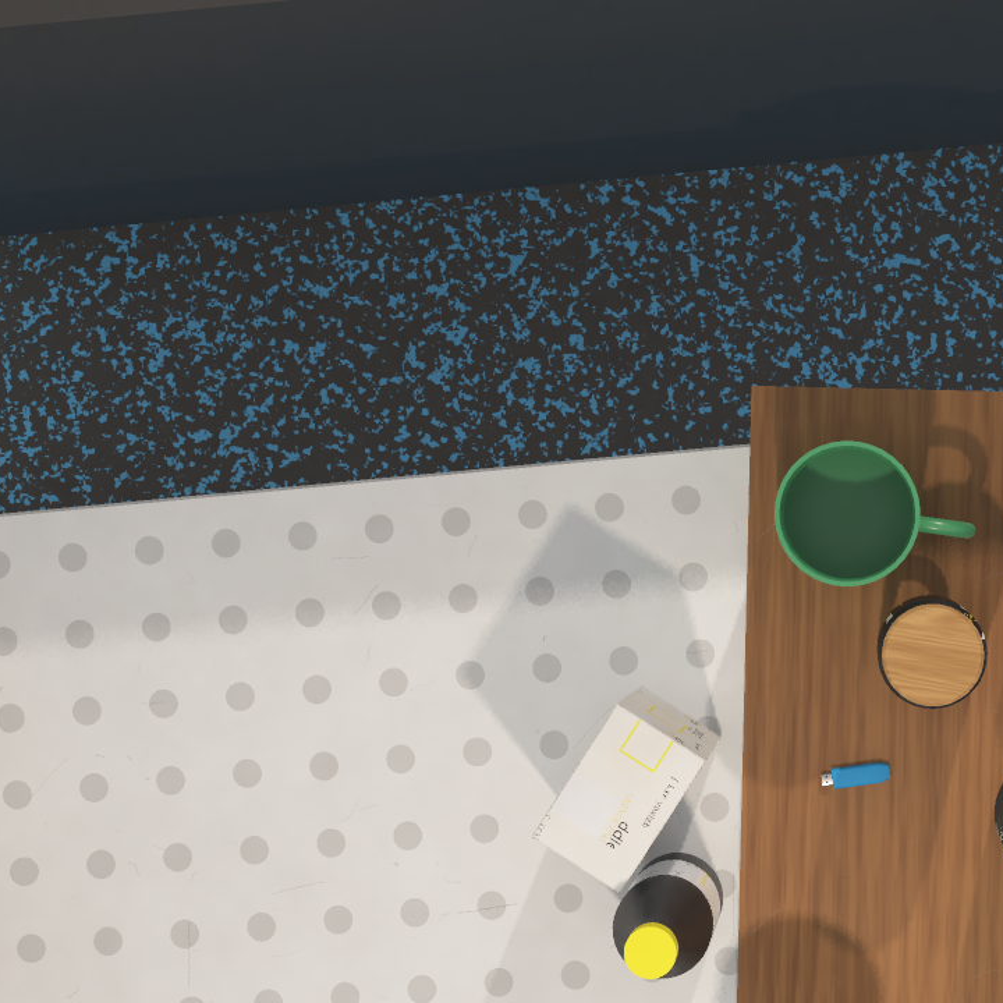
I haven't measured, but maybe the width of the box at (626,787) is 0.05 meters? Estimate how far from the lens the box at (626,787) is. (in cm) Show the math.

Actual span: about 6.2 cm
Endpoints: (583, 758), (670, 815)
Span in pixels = sqrt((670 - 583)^2 + (815 - 758)^2) = 104 px
Focal length: about 2820 px
Depth = focal length * actual span / span in pixels = 2820 * 6.2 / 104 = 168.1 cm
